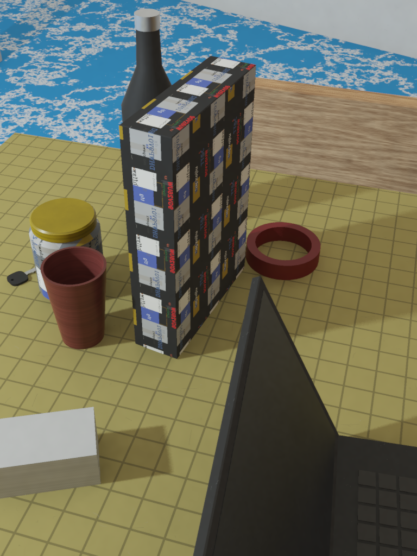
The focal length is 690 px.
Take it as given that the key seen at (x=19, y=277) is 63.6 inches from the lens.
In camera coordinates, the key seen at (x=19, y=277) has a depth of 63.6 inches.
